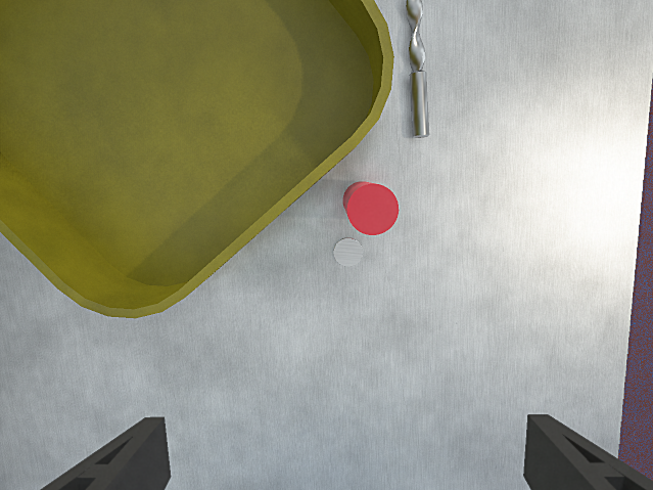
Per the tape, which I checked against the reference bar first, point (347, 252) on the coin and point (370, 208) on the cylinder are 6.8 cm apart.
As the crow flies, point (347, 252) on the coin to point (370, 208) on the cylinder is 6.8 cm.
